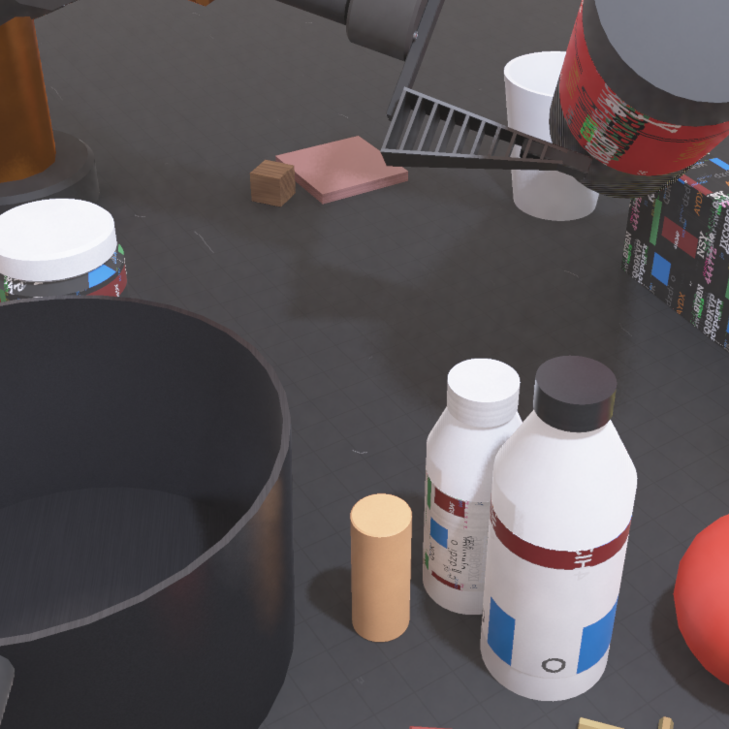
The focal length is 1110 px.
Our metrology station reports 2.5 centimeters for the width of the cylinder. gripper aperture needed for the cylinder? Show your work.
Real size ≈ 2.5 cm (your figure)
Answer: 2.5 cm
